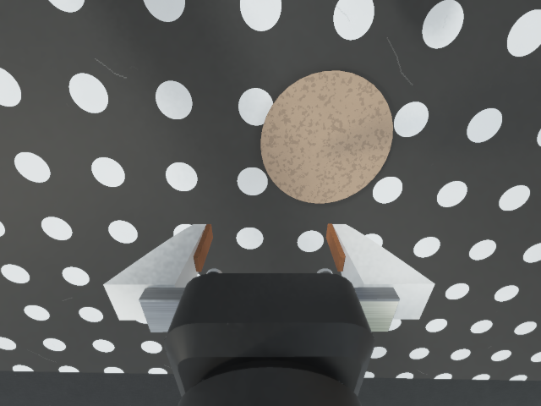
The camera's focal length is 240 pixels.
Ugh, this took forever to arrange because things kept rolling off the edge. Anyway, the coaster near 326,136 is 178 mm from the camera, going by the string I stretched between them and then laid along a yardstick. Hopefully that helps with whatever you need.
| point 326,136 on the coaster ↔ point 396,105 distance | 53 mm |
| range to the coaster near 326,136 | 178 mm |
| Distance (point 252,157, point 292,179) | 36 mm |
